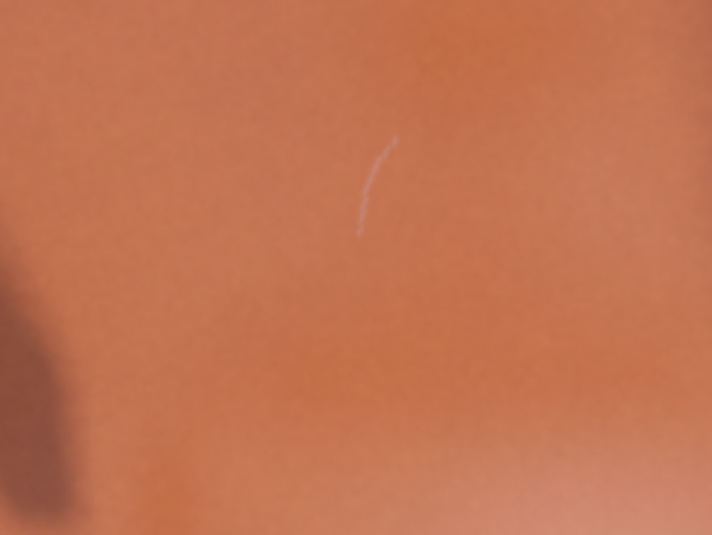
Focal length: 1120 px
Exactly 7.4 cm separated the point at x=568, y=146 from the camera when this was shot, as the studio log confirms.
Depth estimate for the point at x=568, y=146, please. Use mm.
74 mm
